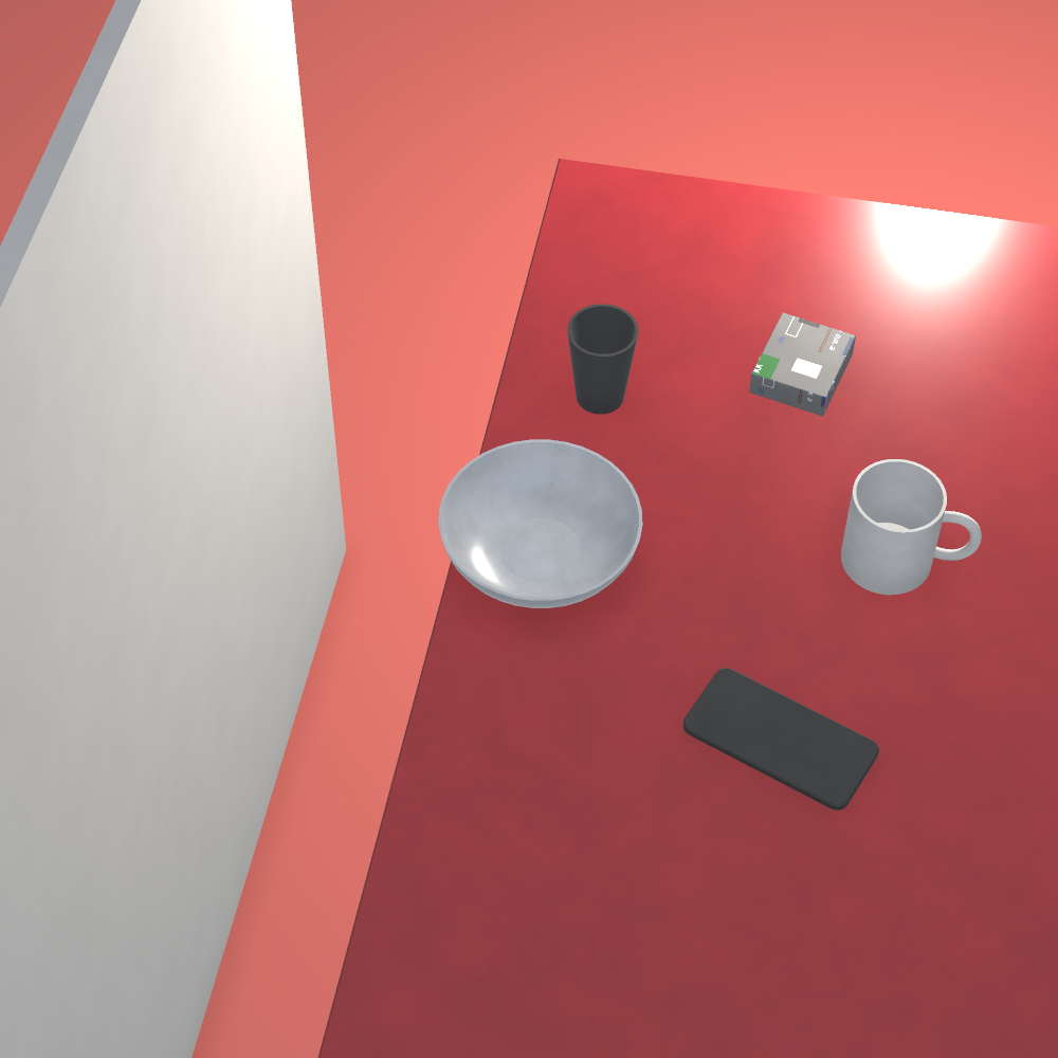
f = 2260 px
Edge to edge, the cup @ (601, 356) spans 0.06 m.
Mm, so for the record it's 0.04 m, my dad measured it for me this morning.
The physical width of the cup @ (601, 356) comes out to 0.04 m.
